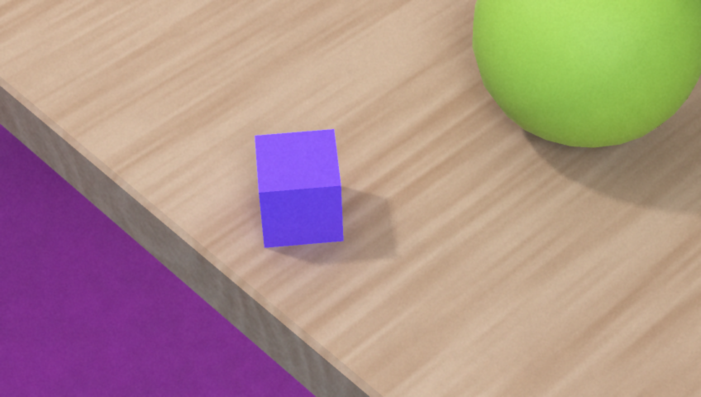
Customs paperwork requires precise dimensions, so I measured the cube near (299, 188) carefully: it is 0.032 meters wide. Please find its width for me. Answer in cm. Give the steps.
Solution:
Real size = 3.2 cm (from the question)
No estimate is needed, so the answer is 3.2 cm.
